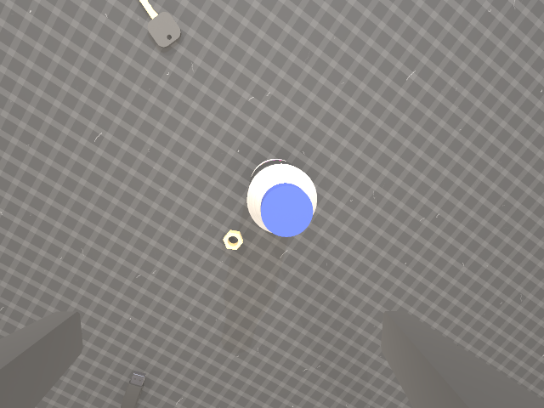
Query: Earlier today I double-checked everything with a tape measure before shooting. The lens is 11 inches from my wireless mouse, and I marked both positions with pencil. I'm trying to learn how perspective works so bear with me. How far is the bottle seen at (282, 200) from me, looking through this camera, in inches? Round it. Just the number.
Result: 7
